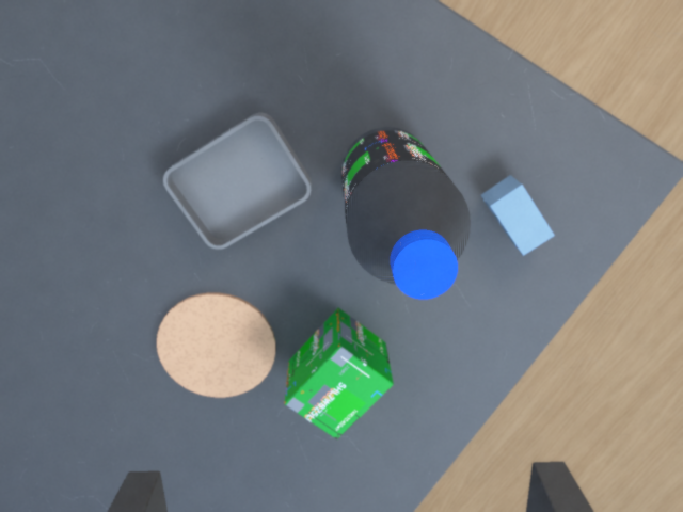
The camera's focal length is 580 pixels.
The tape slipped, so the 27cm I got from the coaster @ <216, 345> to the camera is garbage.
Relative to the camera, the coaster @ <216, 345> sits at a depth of 49cm.
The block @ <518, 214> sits 43cm from the camera.
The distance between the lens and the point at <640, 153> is 44cm.
